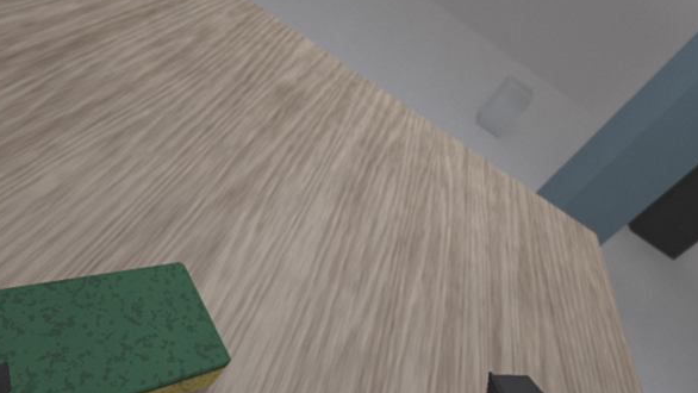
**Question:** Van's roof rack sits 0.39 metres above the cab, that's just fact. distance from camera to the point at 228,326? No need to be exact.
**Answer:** 0.34 metres

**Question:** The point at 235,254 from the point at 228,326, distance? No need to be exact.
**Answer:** 0.06 metres

